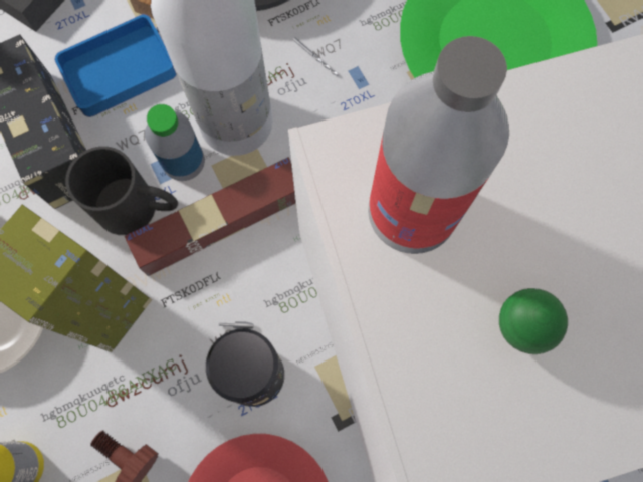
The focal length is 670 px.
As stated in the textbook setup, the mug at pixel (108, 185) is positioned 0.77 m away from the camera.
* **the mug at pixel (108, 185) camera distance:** 0.77 m.
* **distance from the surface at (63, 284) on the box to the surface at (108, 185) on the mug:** 0.26 m.
